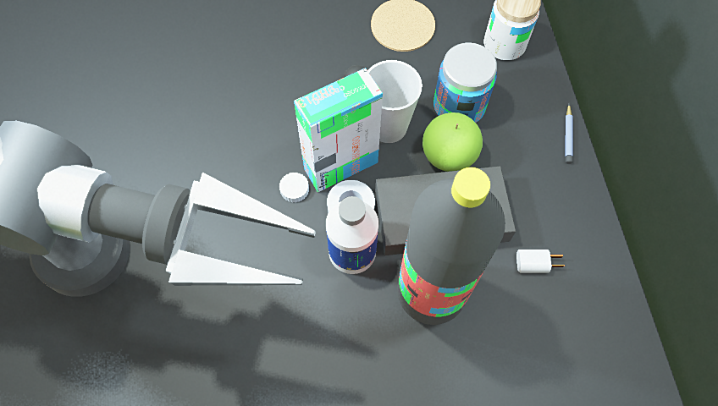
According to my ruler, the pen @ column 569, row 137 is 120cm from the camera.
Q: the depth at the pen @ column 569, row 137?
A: 120cm.
